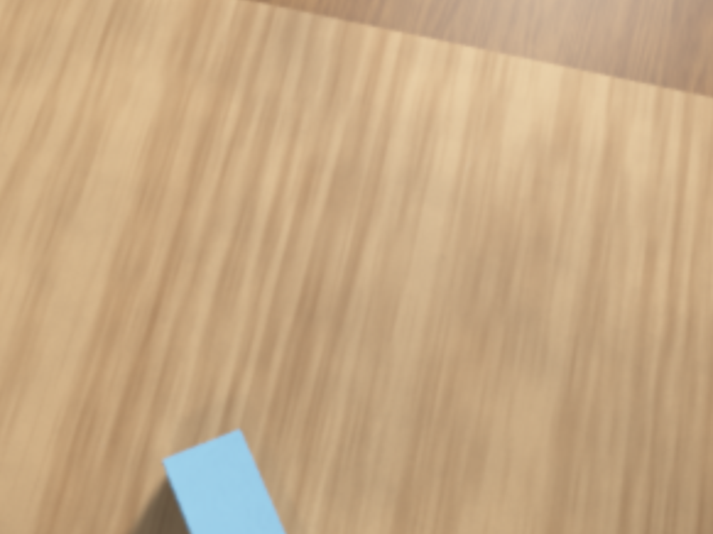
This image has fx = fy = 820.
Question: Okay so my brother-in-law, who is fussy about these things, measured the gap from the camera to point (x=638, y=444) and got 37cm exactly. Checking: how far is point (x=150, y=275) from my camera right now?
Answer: About 36.2cm.

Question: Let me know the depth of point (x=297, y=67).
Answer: About 42cm.

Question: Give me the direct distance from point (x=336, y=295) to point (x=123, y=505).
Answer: About 13.2cm.

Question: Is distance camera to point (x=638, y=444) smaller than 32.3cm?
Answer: No.

